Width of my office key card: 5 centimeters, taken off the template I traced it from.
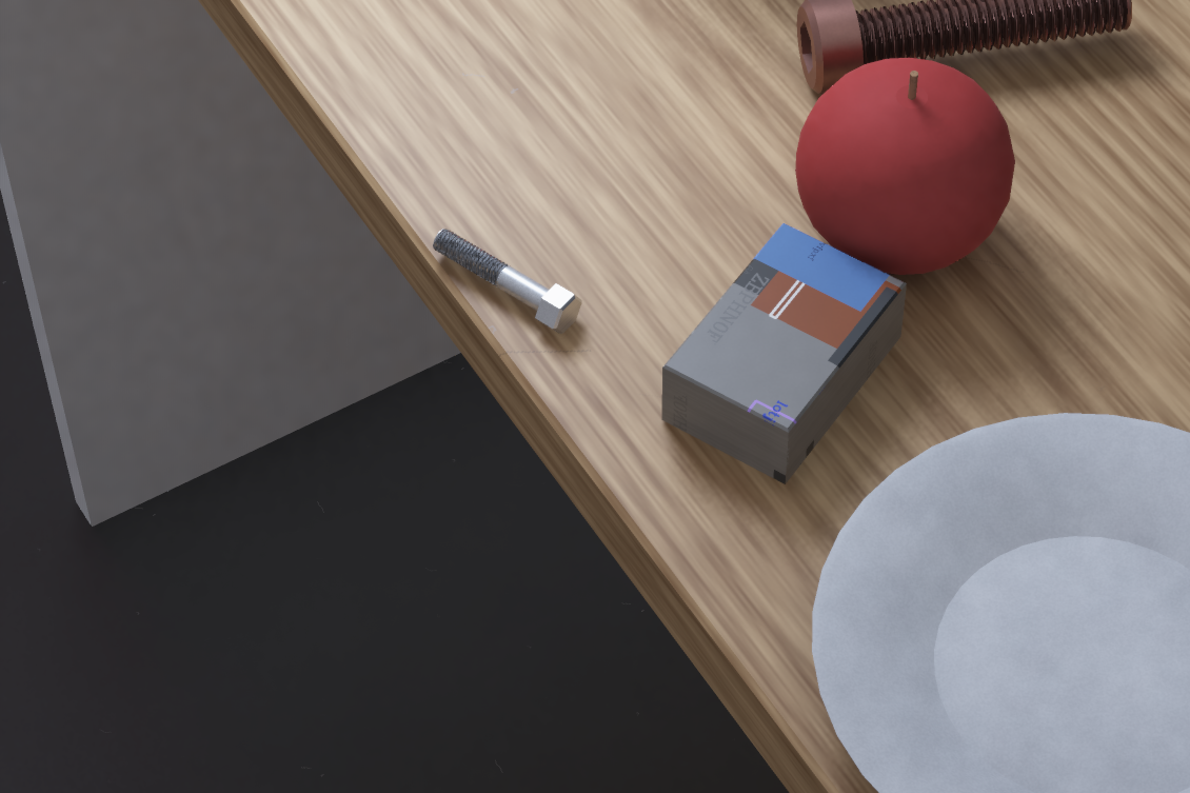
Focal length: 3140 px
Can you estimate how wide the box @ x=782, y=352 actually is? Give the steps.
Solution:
Depth ≈ 94.7 cm
Endpoints: (718, 300), (848, 402)
Size in pixels = √((848 - 718)² + (402 - 300)²) = 165 px
Actual size = depth · size in pixels / focal length = 94.7 · 165 / 3140 = 5.0 cm
